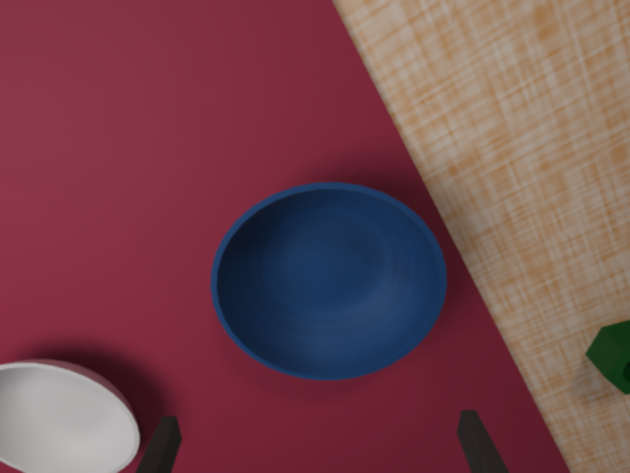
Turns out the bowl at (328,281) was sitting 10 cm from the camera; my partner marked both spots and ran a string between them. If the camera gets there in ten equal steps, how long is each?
1 cm
